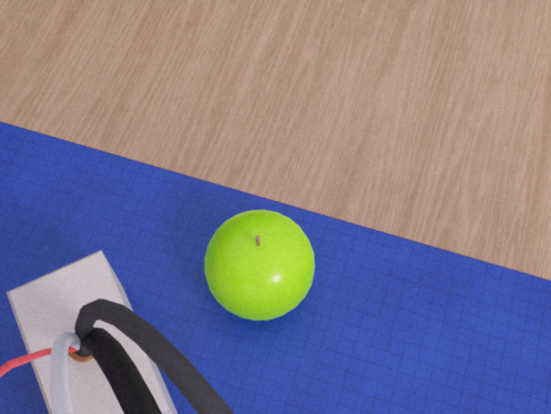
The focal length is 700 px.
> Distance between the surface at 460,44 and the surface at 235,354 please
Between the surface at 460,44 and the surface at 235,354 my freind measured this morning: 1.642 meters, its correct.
1.642 meters
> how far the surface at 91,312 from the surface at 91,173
0.321 meters
